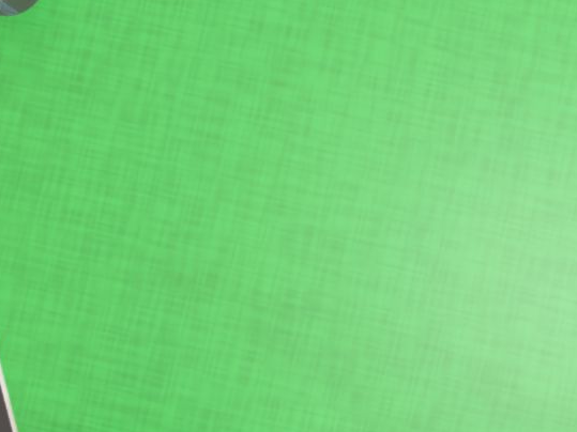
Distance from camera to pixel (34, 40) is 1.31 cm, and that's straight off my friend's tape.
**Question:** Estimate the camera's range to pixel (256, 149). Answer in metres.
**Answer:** About 1.31 meters.

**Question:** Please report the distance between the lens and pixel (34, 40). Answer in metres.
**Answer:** That 1.31 cm doesn't fit this picture. I'd estimate 1.31 meters.

